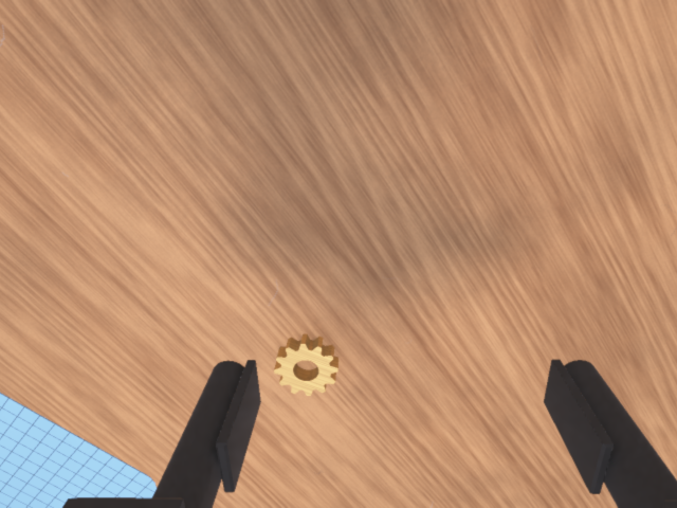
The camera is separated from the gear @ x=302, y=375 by 215 millimeters.
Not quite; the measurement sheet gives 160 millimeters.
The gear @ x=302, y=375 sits 160 millimeters from the camera.
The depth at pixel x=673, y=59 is 117 millimeters.
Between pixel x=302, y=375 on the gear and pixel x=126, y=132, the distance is 93 millimeters.
